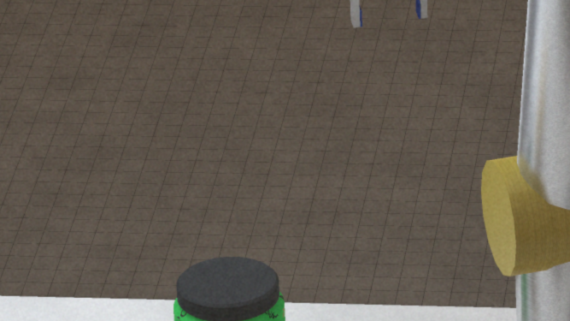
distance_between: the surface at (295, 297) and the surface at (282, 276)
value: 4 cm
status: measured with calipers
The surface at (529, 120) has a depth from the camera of 246 cm.
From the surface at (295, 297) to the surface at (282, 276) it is 4 cm.
